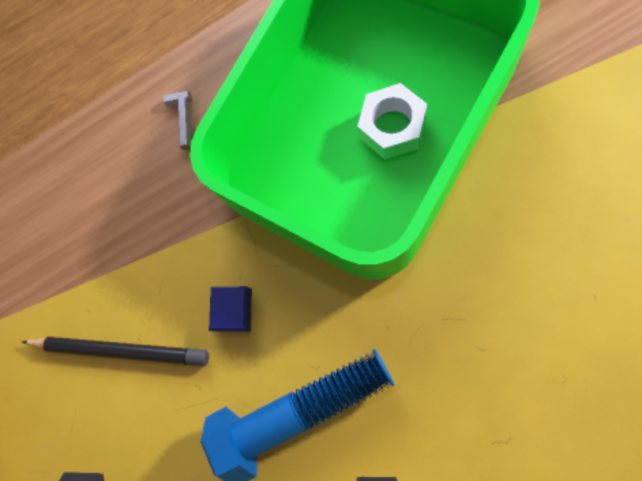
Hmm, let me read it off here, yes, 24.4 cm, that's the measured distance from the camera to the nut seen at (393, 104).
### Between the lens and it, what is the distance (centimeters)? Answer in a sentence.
In camera coordinates, the nut seen at (393, 104) has a depth of 24.4 cm.

